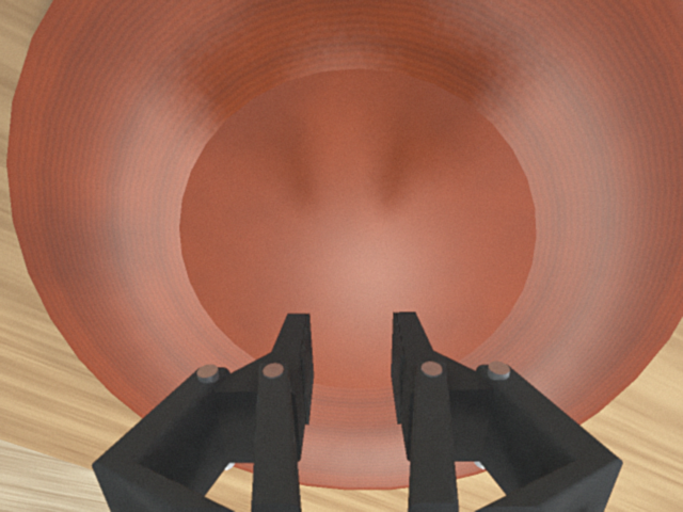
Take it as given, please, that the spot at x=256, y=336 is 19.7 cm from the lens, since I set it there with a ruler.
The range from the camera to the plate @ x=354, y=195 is 16.3 cm.
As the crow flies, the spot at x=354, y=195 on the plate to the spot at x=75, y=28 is 10.2 cm.
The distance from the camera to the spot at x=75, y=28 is 12.4 cm.
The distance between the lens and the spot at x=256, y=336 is 19.7 cm.
